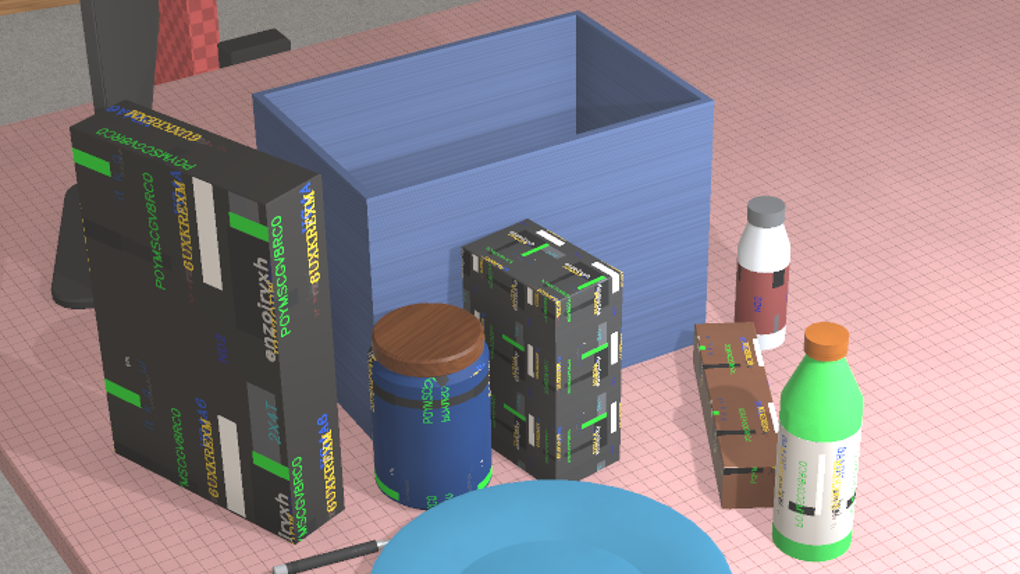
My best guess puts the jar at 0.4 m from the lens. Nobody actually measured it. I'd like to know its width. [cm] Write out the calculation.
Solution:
Depth ~ 156.0 cm
Opposite edges: (370, 407), (488, 404)
Size in pixels = sqrt((488 - 370)**2 + (407 - 404)**2) = 118 px
Focal length ~ 2160 px
Physical size = depth * size in pixels / focal length = 156.0 * 118 / 2160 = 8.5 cm
